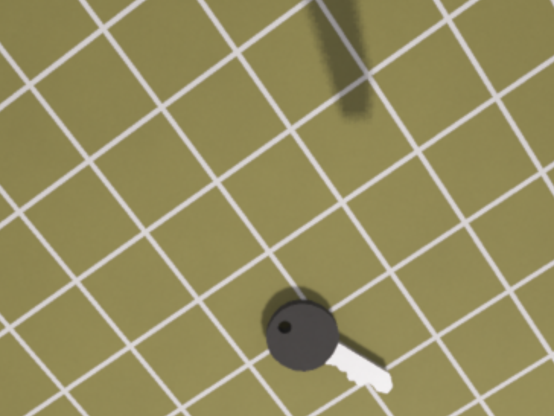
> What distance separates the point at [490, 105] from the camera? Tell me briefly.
Roughly 17.8 centimeters.
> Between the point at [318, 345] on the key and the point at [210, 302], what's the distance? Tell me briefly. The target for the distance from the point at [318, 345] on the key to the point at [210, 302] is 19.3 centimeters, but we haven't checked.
About 3.4 centimeters apart.
